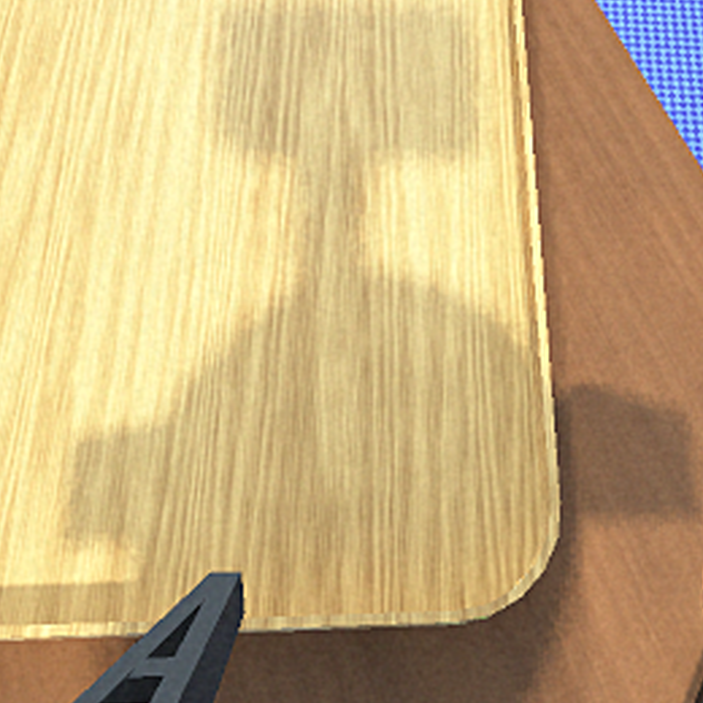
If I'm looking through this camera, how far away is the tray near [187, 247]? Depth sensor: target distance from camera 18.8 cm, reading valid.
18.8 cm
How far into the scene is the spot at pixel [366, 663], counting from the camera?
about 15.9 cm
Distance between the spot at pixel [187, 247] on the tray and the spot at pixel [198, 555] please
about 6.5 cm
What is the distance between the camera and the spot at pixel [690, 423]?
about 16.8 cm
